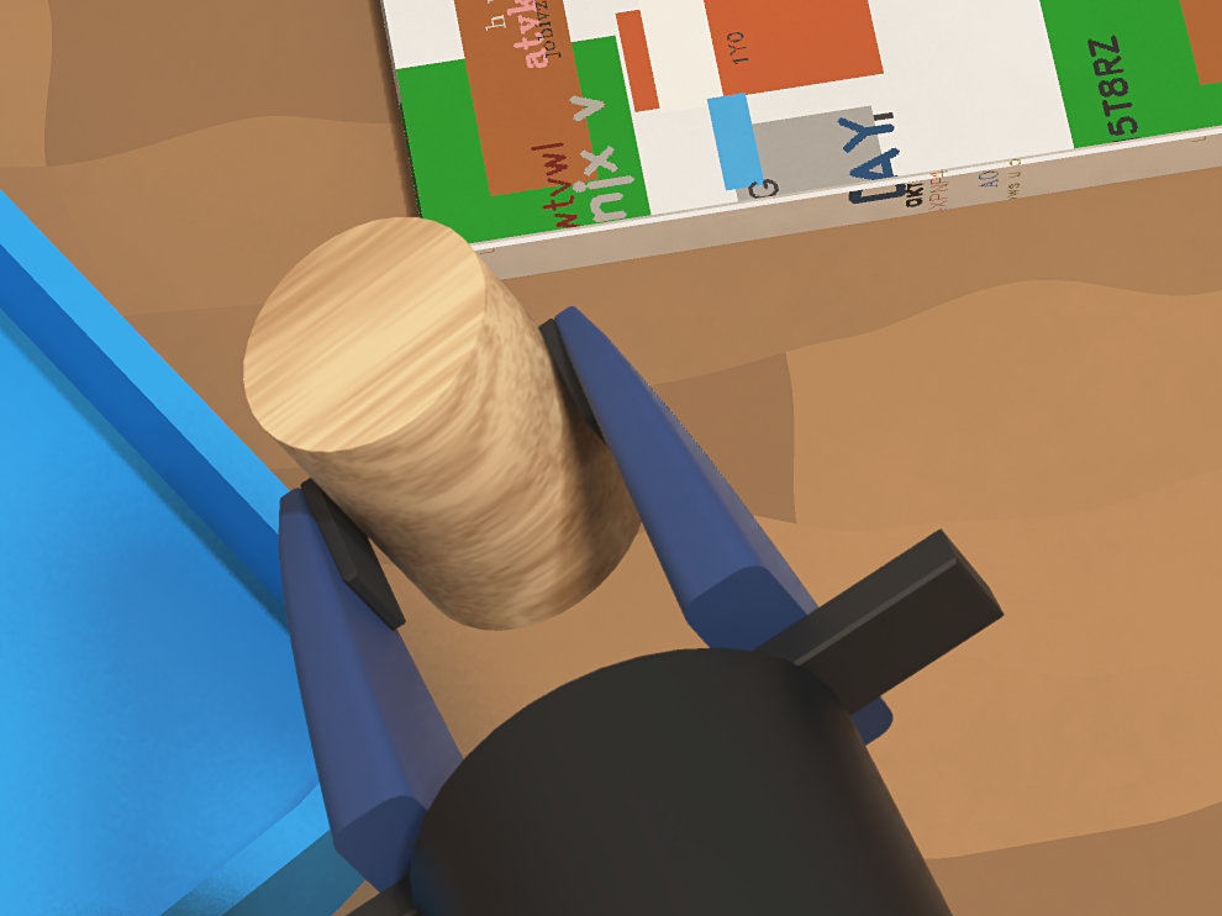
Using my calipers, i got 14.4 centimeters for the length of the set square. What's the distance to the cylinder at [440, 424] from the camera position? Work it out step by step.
Real size ≈ 5.8 cm
Opposite edges: (300, 261), (591, 592)
Apparent size = √((591 - 300)² + (592 - 261)²) = 441 px
Focal length ≈ 6300 px
Distance from the camera = focal length · real size / apparent size = 6300 · 5.8 / 441 = 82.9 cm
